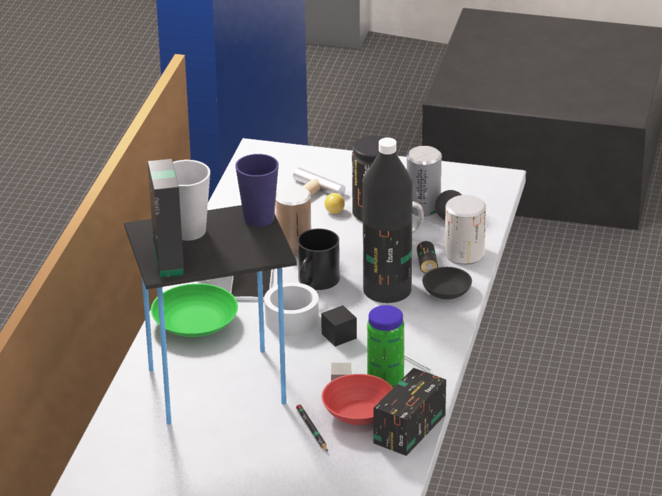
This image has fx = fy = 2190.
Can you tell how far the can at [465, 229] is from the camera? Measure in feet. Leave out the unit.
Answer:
13.1
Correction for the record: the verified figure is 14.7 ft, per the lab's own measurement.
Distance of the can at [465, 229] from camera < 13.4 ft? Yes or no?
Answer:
No.
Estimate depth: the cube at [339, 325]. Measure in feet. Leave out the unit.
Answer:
14
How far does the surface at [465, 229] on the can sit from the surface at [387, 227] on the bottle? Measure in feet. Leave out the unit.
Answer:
0.8
